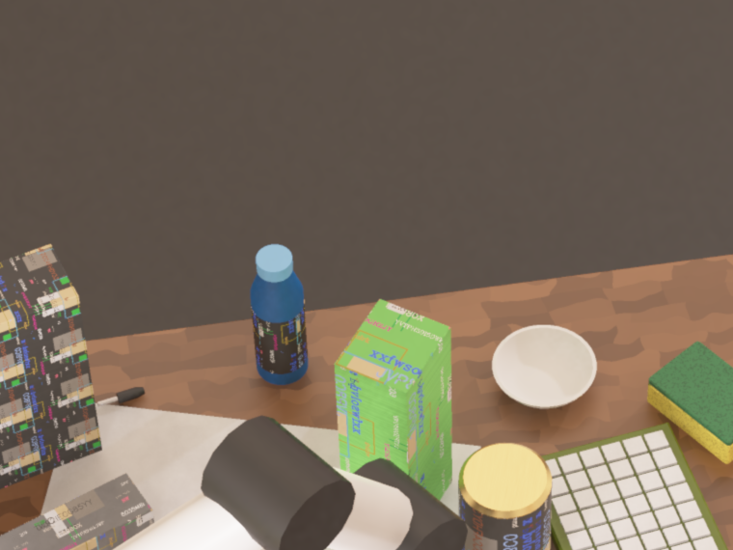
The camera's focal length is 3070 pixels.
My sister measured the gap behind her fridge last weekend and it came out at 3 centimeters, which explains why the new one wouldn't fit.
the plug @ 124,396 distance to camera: 262 centimeters
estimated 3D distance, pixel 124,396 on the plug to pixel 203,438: 8 centimeters
